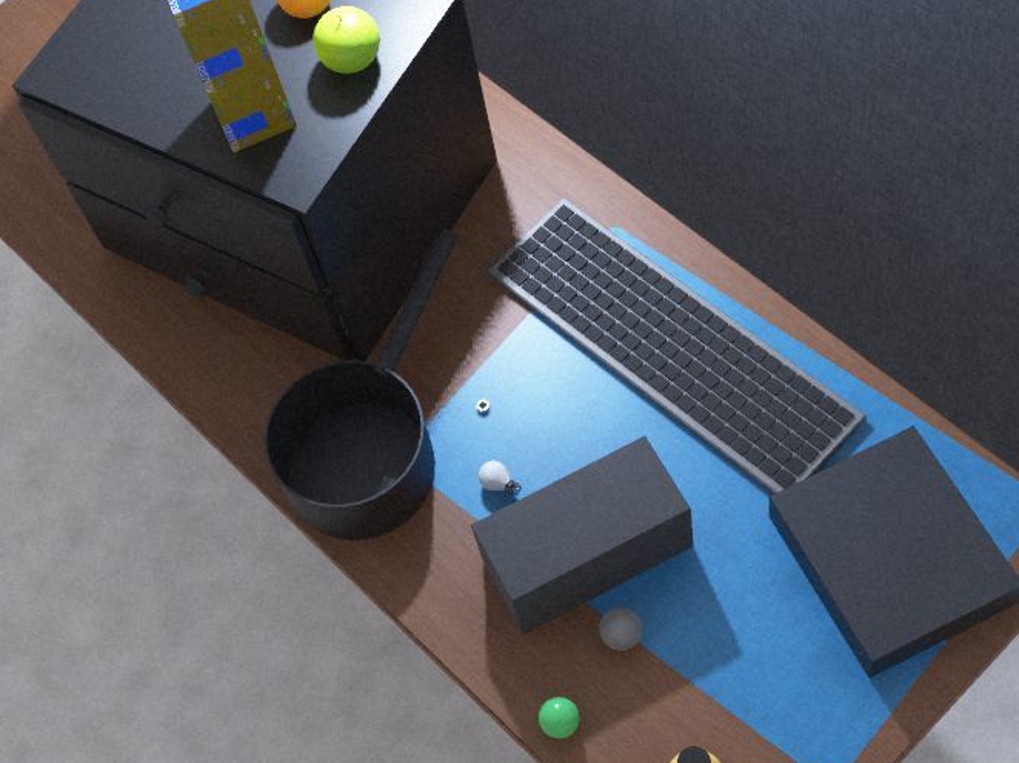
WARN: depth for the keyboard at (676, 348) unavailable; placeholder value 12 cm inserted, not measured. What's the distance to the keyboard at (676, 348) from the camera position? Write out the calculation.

True size ≈ 13.1 cm
Edge pixels: (640, 393), (708, 302)
Size in the image = √((708 − 640)² + (393 − 302)²) = 114 px
Focal length ≈ 1790 px
Distance from the camera = focal length × true size ÷ size in the image = 1790 × 13.1 ÷ 114 = 205.7 cm
